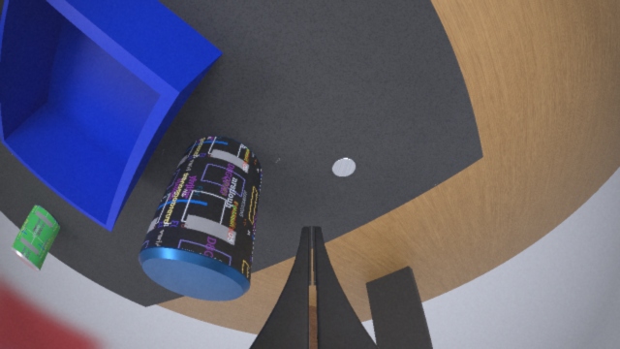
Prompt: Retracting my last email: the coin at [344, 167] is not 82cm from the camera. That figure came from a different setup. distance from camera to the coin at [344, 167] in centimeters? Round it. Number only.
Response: 21

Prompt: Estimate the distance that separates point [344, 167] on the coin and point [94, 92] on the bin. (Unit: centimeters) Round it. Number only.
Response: 24

